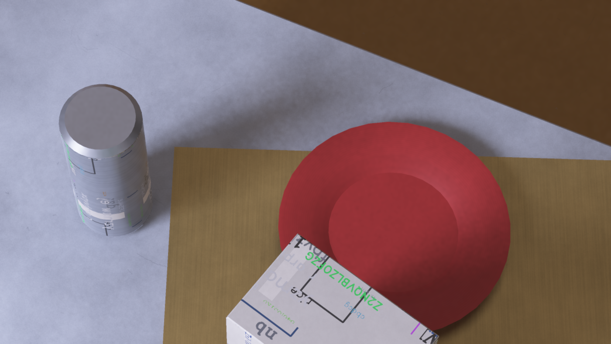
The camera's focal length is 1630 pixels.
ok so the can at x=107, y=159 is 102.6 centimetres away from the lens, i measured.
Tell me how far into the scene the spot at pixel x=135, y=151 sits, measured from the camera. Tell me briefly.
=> Depth: 104.1 centimetres.
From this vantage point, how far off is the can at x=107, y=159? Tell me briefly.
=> The answer is 102.6 centimetres.
